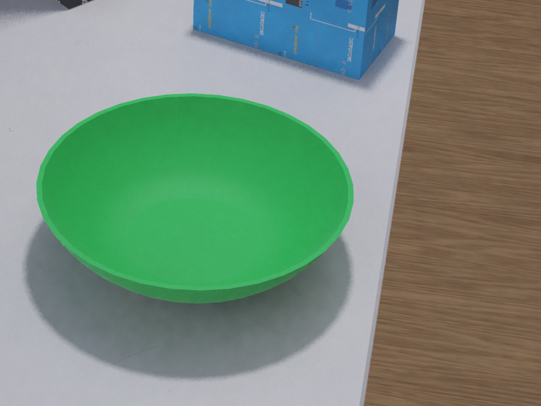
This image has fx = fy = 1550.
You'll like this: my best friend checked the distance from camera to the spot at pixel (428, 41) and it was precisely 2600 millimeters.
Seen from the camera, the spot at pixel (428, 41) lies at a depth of 2600 millimeters.
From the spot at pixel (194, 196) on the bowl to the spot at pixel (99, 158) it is 59 millimeters.
